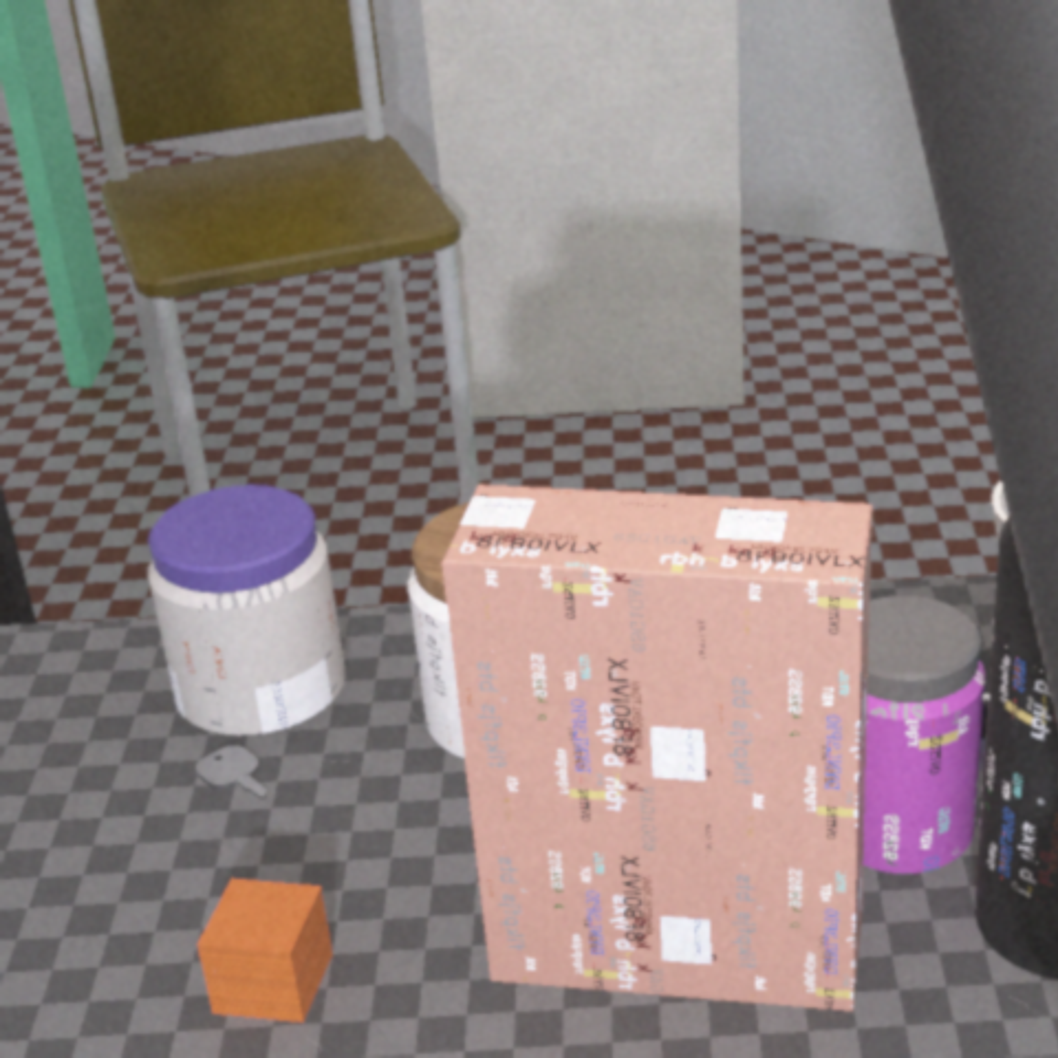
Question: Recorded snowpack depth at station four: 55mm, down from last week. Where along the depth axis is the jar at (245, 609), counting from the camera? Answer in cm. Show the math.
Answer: Physical span: about 8.0 cm
Edges: (162, 628), (332, 592)
Span in the image = sqrt((332 - 162)^2 + (628 - 592)^2) = 174 px
Focal length: about 1910 px
Depth = focal length * physical span / span in the image = 1910 * 8.0 / 174 = 87.8 cm
